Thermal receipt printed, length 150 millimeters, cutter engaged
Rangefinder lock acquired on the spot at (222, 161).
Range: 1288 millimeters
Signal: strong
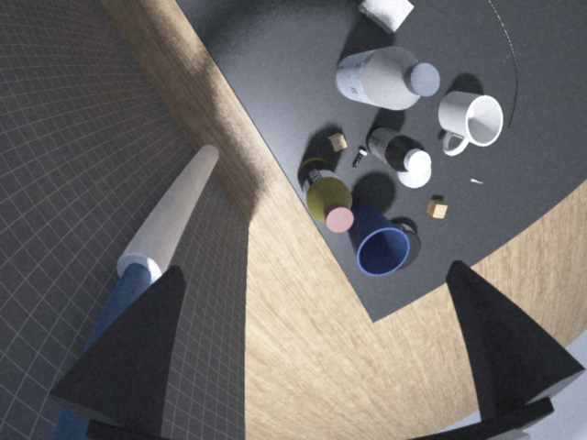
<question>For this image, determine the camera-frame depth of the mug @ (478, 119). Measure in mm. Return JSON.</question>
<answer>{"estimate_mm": 424}</answer>
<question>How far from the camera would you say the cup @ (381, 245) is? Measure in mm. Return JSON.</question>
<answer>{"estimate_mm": 465}</answer>
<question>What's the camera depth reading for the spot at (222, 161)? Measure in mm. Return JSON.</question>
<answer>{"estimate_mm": 1288}</answer>
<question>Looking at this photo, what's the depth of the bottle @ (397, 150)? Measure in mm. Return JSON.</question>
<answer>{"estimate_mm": 350}</answer>
